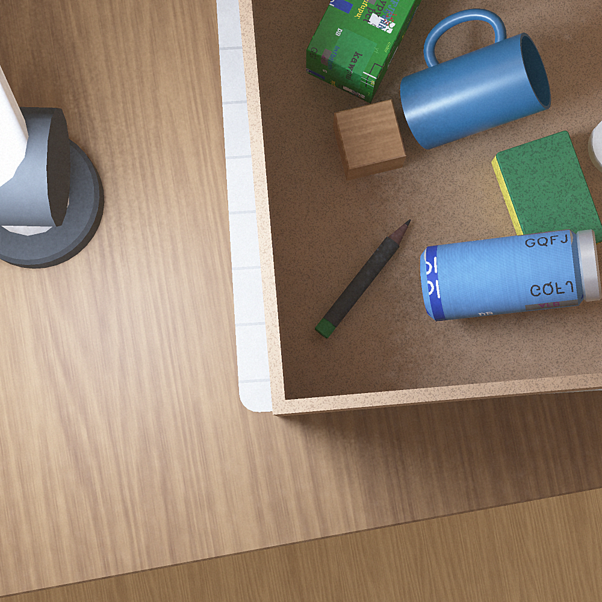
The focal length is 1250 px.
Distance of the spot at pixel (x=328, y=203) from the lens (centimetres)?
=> Somewhere near 114.2 centimetres.
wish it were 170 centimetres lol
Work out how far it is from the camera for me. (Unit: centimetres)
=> Approximately 114.2 centimetres.
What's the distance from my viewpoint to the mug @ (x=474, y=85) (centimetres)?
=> Around 105.8 centimetres.
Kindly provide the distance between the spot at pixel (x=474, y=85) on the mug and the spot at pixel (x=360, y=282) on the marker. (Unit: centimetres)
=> Around 20 centimetres, point to point.
